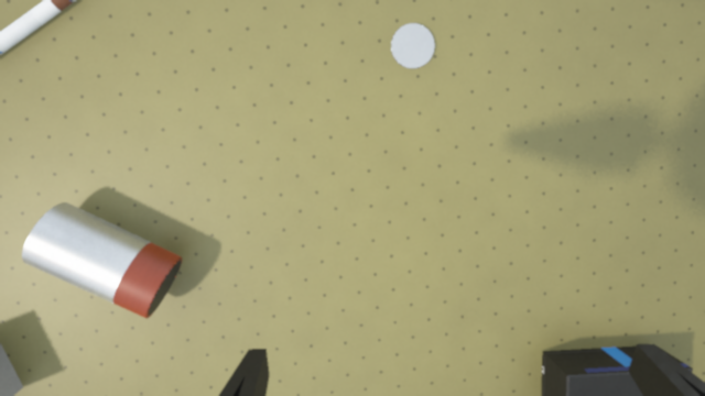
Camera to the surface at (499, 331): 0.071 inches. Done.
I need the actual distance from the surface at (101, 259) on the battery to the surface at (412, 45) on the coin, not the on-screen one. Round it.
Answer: 7 inches
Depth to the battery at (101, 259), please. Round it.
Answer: 8 inches
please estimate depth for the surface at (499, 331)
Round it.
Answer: About 10 inches, going by the photo. Is 0.071 inches a typo?
